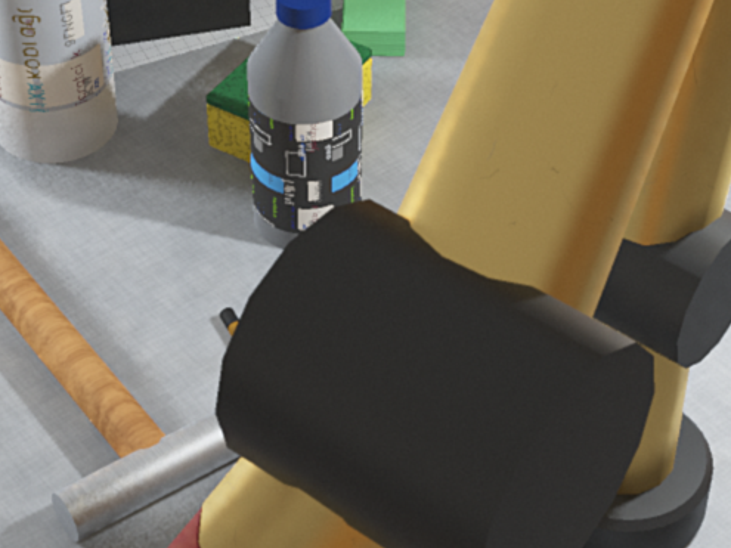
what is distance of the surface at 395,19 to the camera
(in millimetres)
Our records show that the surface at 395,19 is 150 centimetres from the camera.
1500 mm
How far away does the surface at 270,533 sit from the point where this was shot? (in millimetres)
approximately 567 mm
